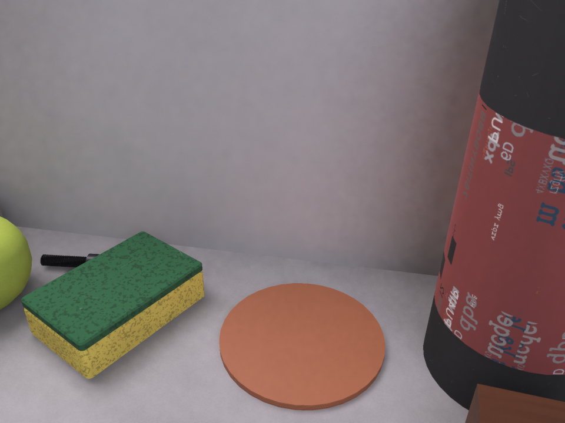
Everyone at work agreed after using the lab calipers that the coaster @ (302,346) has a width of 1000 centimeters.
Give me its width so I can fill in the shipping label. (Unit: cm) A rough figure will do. It looks closer to 9 centimeters, so I'd double-check that 1000 centimeters.
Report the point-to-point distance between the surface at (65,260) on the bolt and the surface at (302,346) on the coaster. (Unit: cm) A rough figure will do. 17 centimeters or so.
